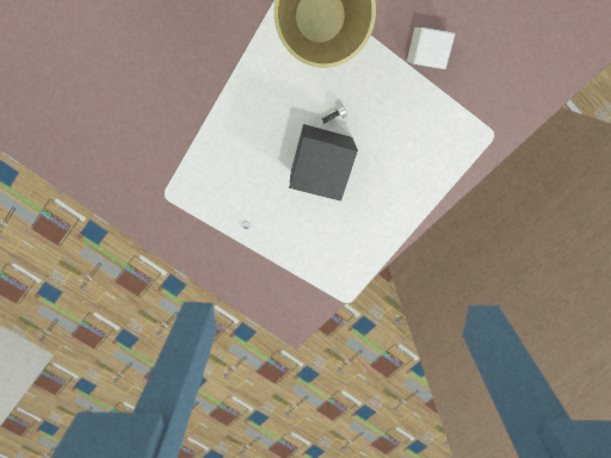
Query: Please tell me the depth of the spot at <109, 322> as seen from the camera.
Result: Roughly 149 cm
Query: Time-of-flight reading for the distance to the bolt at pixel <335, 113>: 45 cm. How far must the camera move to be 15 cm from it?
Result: 30 cm
